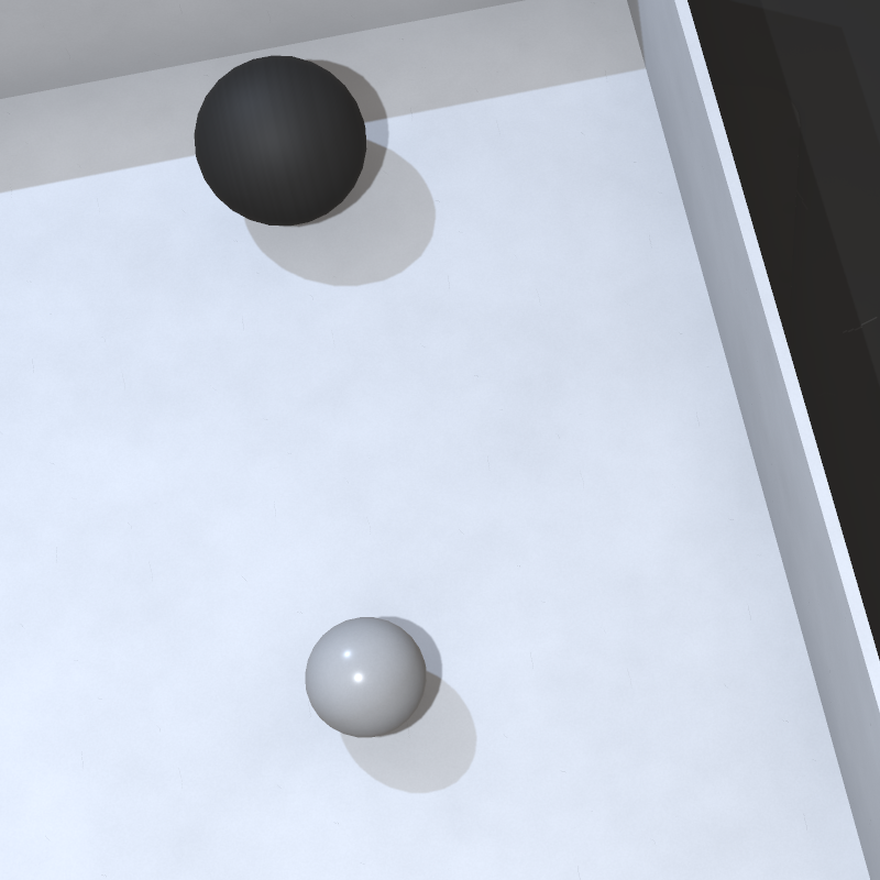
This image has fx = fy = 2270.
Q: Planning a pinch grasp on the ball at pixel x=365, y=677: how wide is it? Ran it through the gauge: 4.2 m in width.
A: That 4.2 m doesn't fit this picture. I'd estimate 4.2cm.
